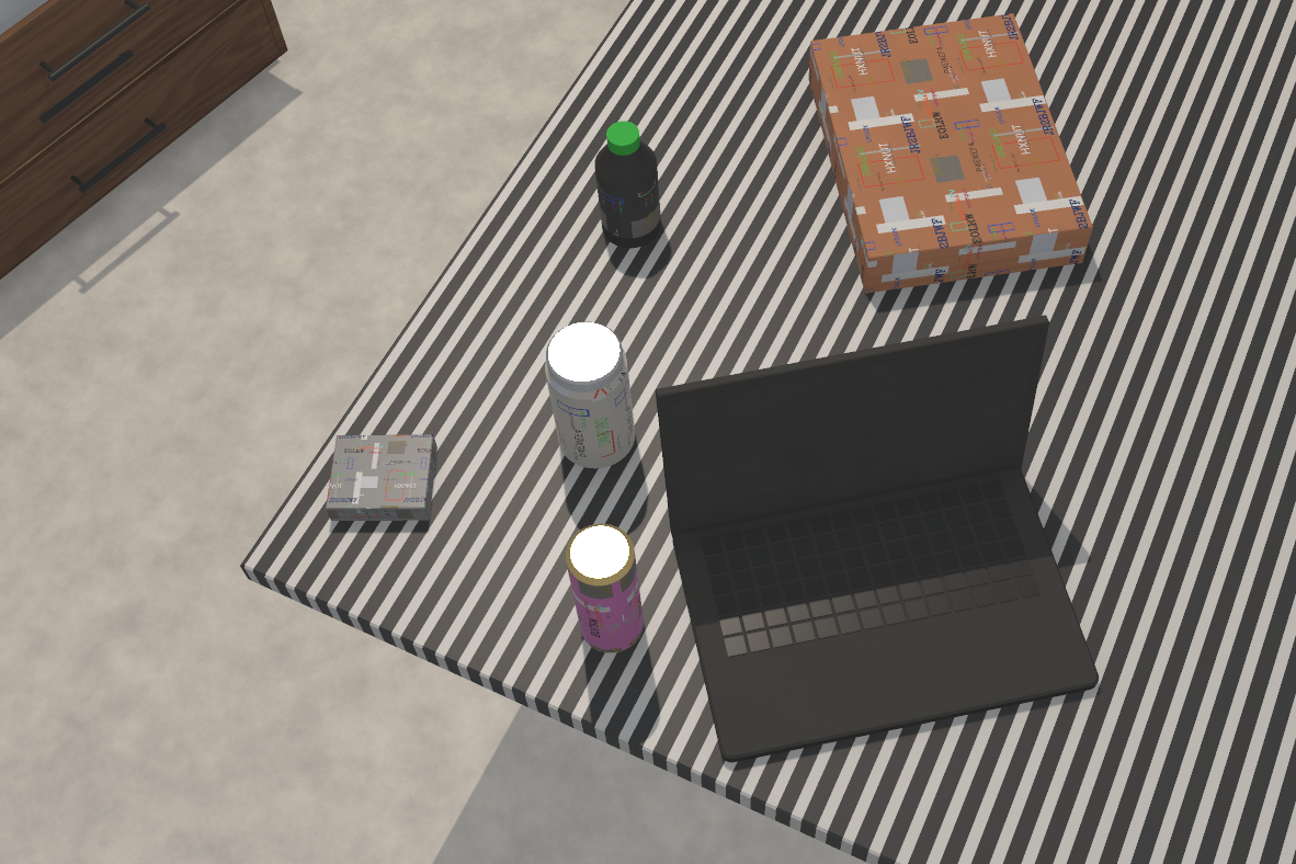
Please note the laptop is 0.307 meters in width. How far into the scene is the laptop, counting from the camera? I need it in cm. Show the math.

Real size = 30.7 cm (as stated)
Opposite edges: (680, 578), (1035, 510)
Size in pixels = √((1035 − 680)² + (578 − 510)²) = 361 px
Focal length ≈ 1540 px
Distance from the camera = focal length × real size ÷ size in pixels = 1540 × 30.7 ÷ 361 = 131.0 cm
